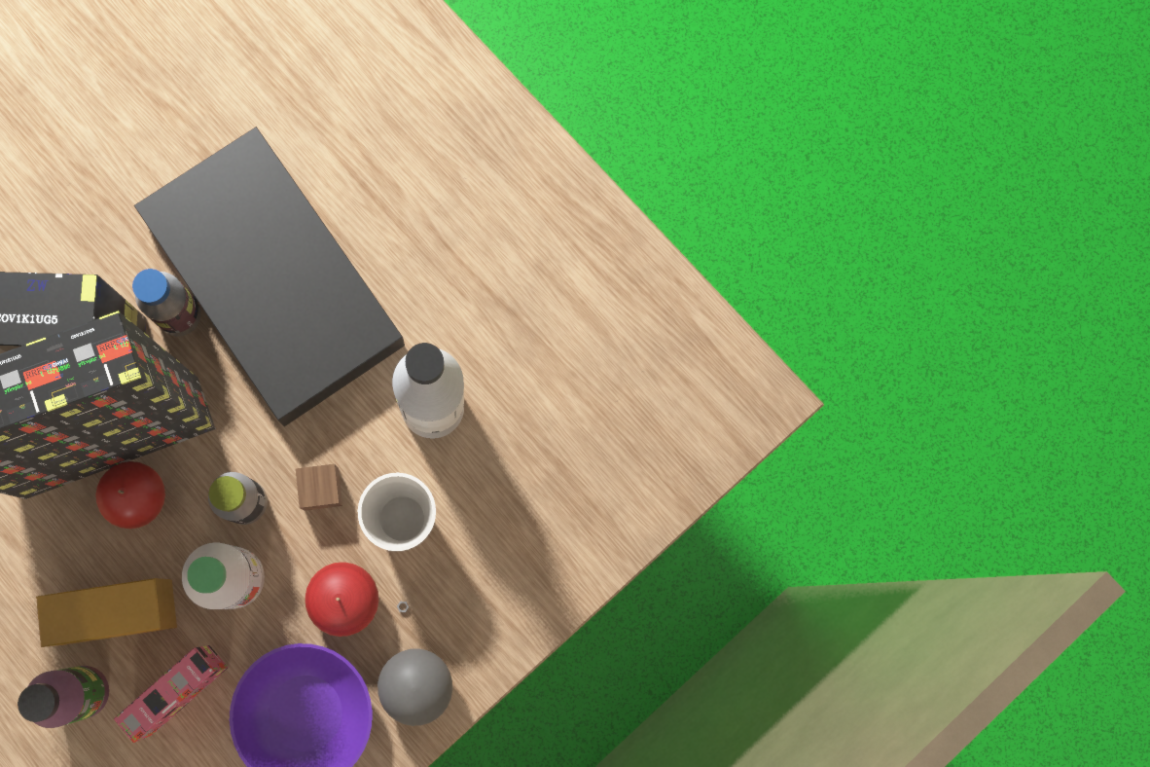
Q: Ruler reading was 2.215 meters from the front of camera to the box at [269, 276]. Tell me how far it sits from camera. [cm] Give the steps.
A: Distance ≈ 221.5 cm (given)
So the depth is 221.5 cm.
